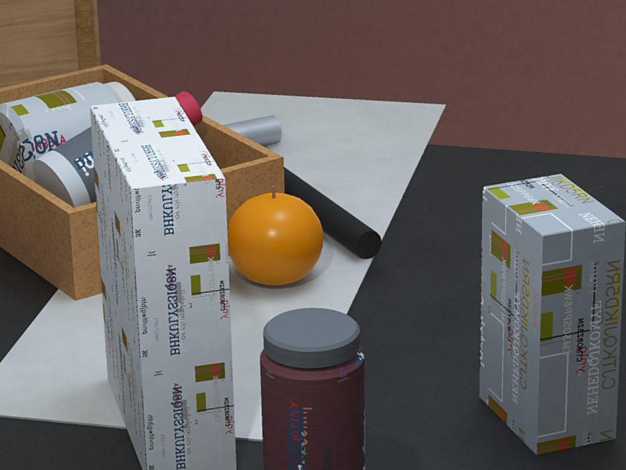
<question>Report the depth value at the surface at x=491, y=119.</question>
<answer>4.62 m</answer>
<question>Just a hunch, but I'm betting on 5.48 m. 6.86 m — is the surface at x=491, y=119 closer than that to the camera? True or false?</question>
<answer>true</answer>
